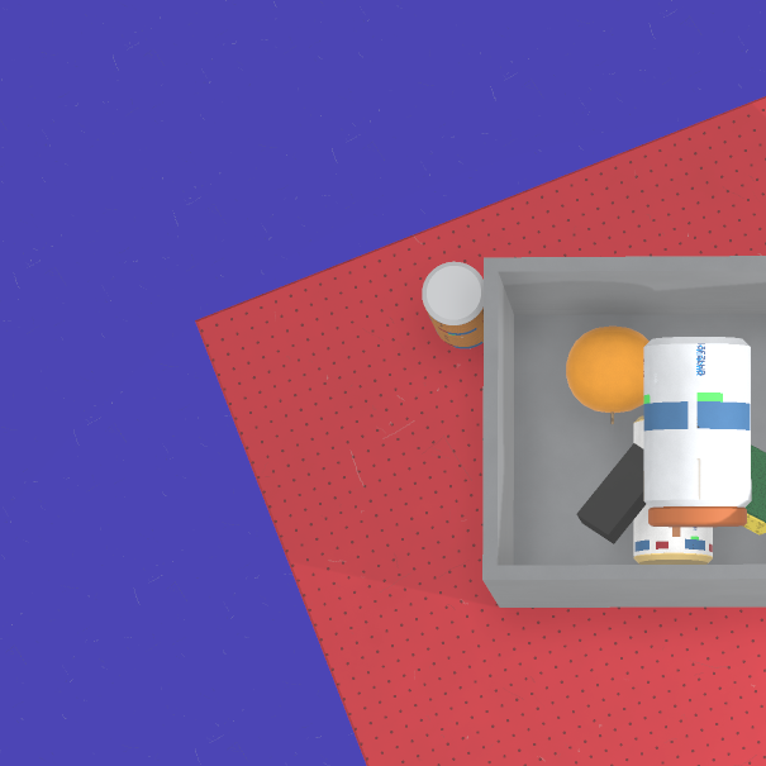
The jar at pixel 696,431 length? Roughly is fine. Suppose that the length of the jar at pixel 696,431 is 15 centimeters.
15 centimeters
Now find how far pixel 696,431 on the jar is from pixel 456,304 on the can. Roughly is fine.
24 centimeters
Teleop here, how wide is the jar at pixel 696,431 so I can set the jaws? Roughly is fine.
8 centimeters
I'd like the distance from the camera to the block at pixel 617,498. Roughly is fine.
394 centimeters
